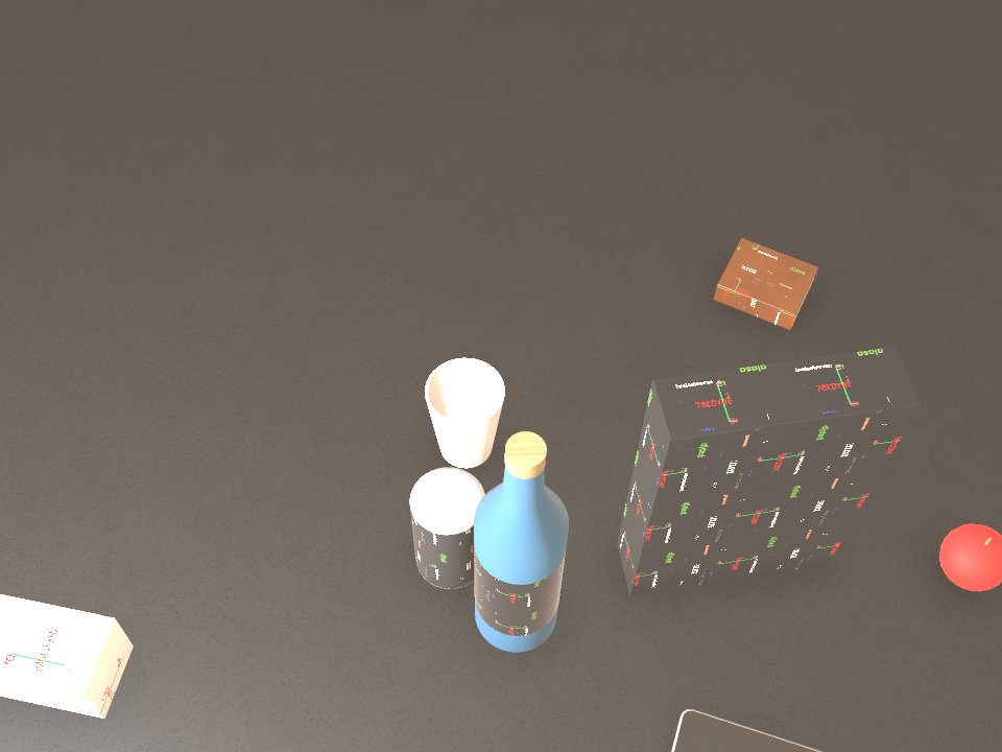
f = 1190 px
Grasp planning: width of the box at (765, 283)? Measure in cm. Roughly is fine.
9 centimeters
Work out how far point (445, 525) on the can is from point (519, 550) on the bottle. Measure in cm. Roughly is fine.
12 centimeters
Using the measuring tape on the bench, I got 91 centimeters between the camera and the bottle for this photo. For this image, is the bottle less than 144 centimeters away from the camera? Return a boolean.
true
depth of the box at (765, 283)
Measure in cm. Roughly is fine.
128 centimeters
